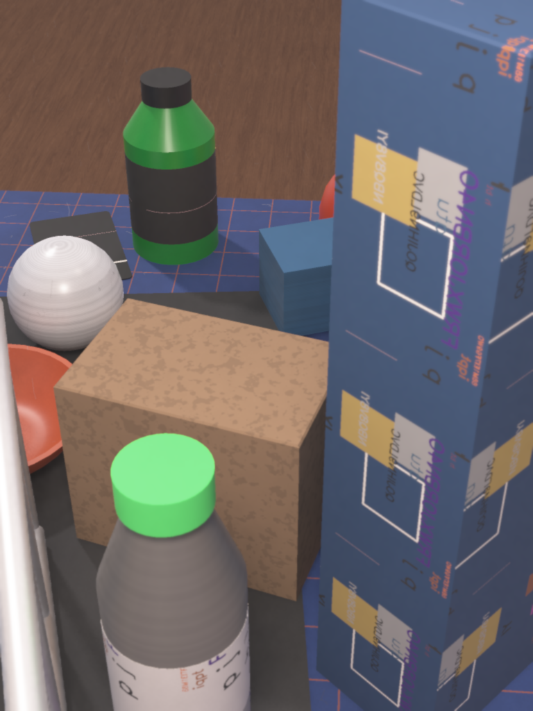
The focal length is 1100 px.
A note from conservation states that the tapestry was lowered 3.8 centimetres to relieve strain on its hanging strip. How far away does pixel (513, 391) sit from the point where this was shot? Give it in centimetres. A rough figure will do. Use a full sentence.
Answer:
In camera coordinates, pixel (513, 391) has a depth of 32 centimetres.
